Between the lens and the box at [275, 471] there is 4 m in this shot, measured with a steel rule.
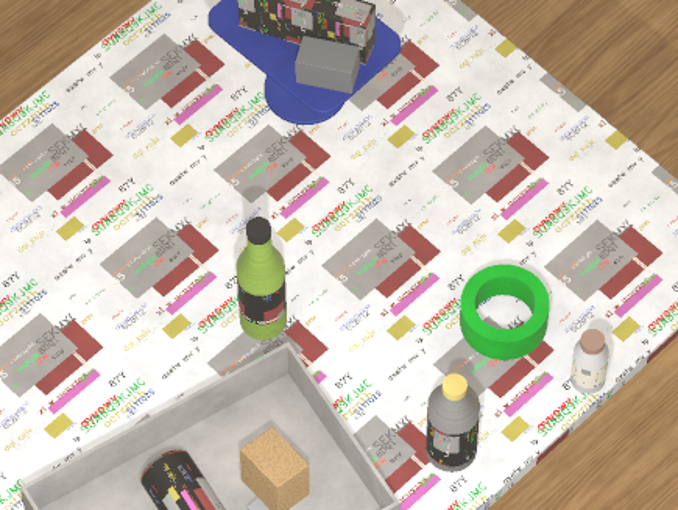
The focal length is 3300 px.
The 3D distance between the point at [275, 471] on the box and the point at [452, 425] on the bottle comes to 0.2 m.
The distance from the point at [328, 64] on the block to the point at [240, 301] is 0.3 m.
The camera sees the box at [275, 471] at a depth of 4 m.
